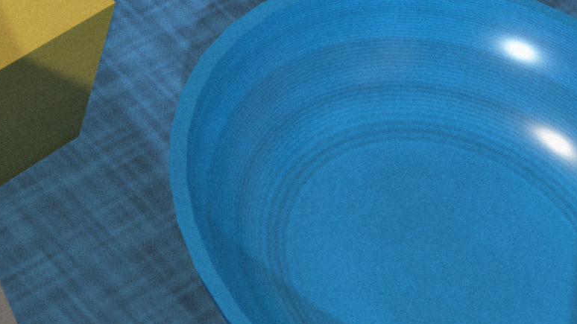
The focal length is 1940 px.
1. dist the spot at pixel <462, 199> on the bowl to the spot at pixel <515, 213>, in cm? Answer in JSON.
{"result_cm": 1.1}
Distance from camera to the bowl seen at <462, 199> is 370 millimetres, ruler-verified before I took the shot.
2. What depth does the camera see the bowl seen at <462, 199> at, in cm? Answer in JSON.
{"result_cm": 37}
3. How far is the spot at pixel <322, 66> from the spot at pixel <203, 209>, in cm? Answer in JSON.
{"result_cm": 4.9}
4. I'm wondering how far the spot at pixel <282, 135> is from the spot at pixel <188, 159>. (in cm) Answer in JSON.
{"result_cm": 3.4}
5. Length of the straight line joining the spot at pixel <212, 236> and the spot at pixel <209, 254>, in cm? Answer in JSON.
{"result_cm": 0.8}
